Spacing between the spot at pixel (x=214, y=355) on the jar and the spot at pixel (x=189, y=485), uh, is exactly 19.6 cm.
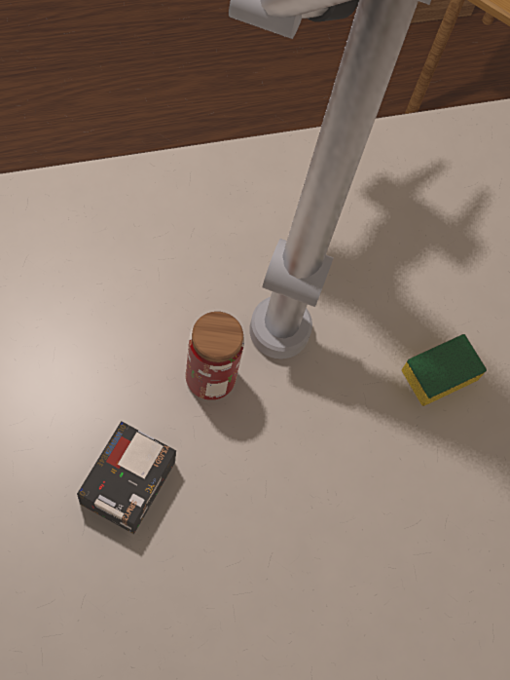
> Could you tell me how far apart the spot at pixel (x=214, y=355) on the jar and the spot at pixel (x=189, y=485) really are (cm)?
19.6 cm.
